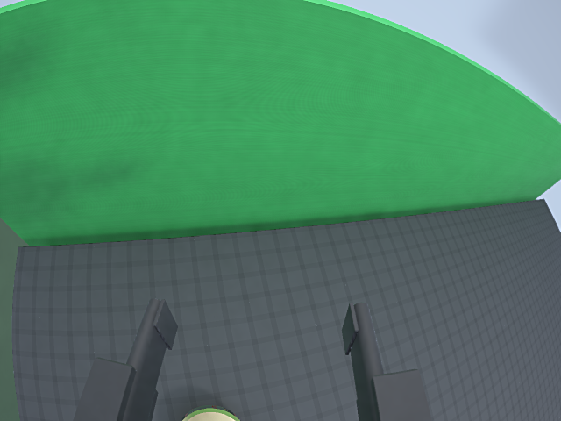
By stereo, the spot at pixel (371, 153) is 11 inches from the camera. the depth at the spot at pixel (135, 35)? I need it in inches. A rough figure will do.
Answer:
5 inches
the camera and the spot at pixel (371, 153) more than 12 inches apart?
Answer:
no
